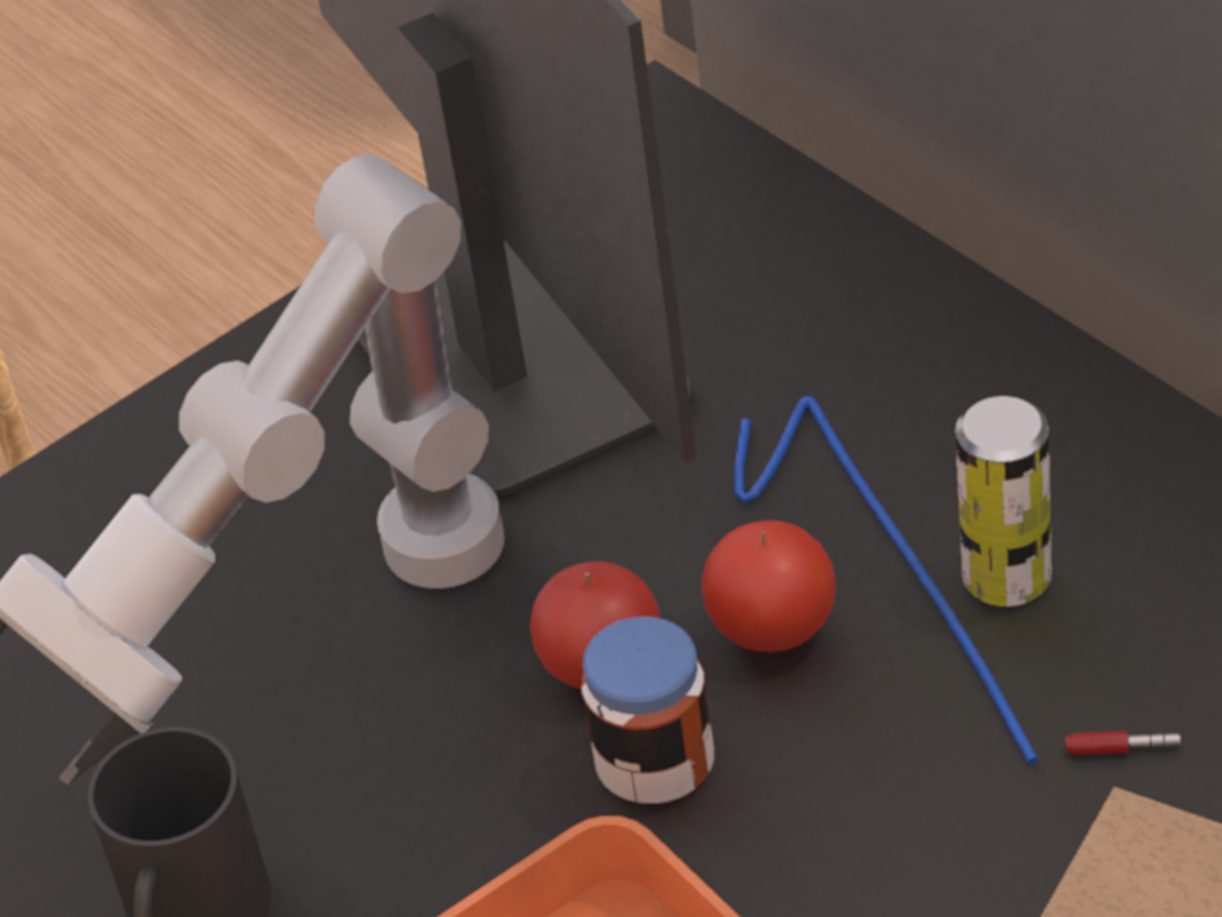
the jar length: 0.11 meters
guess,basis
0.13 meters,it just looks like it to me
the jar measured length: 0.11 meters
